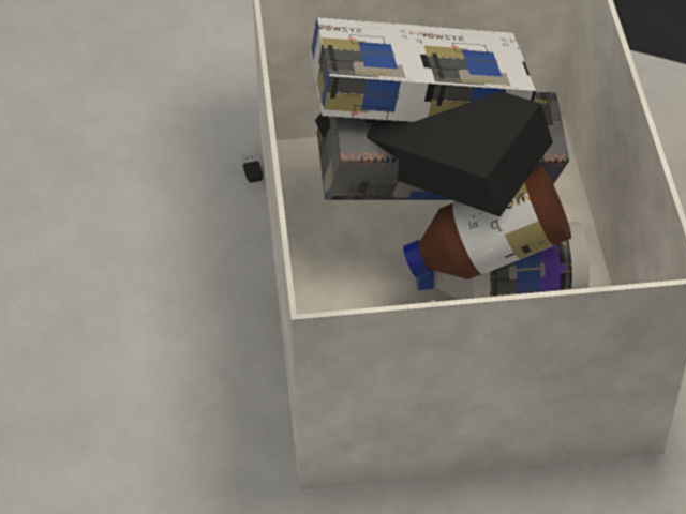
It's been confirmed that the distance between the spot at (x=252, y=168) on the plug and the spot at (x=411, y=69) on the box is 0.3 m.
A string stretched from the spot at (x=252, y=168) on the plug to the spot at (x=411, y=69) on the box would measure 0.3 m.
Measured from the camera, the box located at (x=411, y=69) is 1.5 m away.
